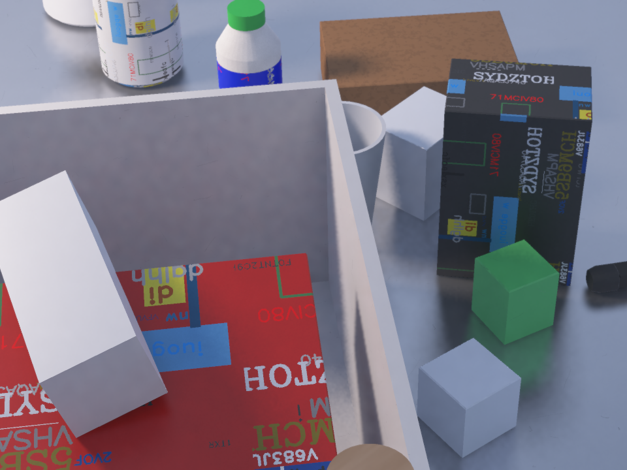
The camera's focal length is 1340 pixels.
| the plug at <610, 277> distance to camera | 94.8 cm |
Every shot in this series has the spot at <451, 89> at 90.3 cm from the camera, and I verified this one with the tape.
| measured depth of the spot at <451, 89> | 90.3 cm |
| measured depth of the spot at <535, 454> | 84.3 cm |
